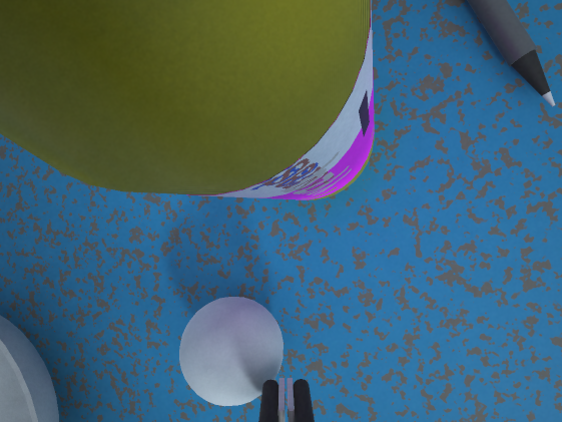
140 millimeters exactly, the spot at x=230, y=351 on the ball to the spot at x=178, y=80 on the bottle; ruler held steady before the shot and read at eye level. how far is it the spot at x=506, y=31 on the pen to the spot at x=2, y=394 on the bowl approximately 358 millimeters
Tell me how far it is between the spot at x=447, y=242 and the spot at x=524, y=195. approximately 40 millimeters
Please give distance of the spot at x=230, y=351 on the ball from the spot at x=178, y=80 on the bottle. 140 millimeters
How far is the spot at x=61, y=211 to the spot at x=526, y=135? approximately 264 millimeters
